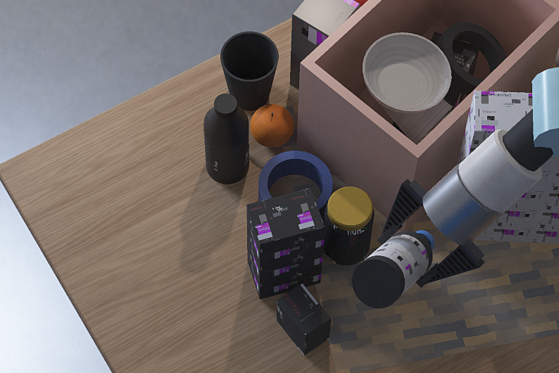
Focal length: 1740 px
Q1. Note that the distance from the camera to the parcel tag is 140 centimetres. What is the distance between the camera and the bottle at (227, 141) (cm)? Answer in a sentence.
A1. Along the camera's viewing axis, the bottle at (227, 141) is 229 centimetres out.

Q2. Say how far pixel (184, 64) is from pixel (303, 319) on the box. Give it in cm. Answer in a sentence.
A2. Going straight from pixel (303, 319) on the box to pixel (184, 64) covers 143 centimetres.

